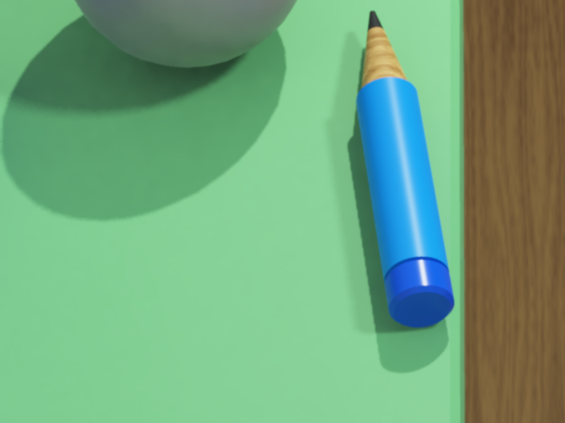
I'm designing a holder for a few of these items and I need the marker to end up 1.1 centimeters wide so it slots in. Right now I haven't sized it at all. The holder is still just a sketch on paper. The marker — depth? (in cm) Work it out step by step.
Actual size ≈ 1.4 cm
Opposite edges: (367, 173), (429, 163)
Apparent size = √((429 - 367)² + (173 - 163)²) = 63 px
Focal length ≈ 2680 px
Distance from the camera = focal length · actual size / apparent size = 2680 · 1.4 / 63 = 59.6 cm
